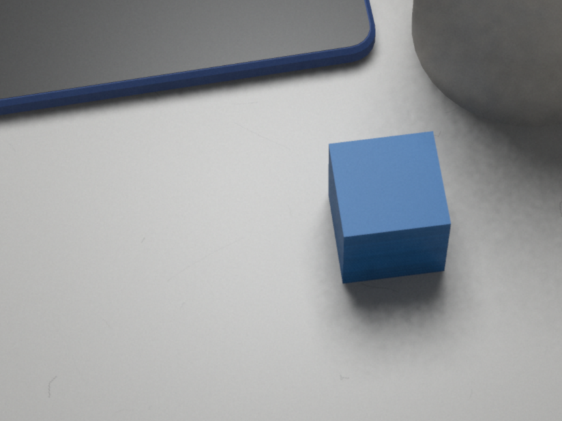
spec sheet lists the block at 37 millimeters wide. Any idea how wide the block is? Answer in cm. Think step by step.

Actual size = 3.7 cm (from the question)
There's nothing to calculate: the width is 3.7 cm.
